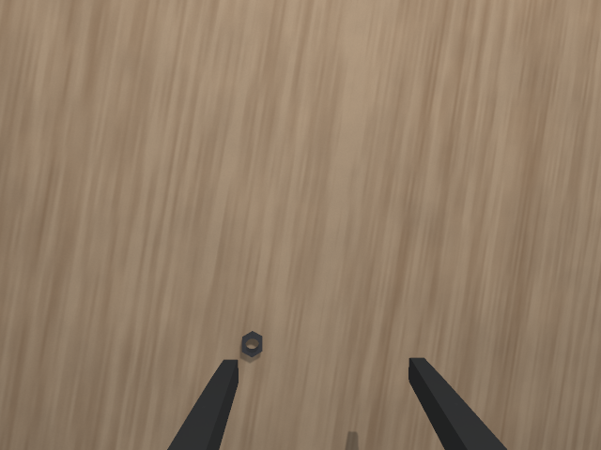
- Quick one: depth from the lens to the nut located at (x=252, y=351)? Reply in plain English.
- 21.1 centimetres from the camera.
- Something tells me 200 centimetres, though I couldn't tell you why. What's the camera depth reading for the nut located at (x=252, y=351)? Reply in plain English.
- 21.1 centimetres from the camera.
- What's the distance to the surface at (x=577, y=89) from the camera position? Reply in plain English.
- Roughly 24.6 centimetres from the viewpoint.
